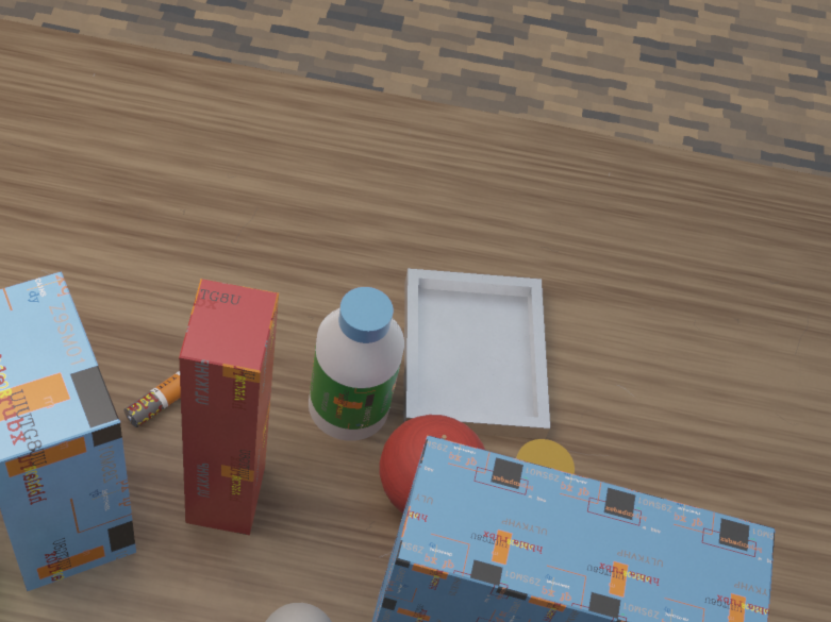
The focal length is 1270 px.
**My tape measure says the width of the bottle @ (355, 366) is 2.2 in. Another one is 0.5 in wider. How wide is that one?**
2.7 in

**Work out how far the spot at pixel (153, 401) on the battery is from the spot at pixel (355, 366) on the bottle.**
~6.1 in

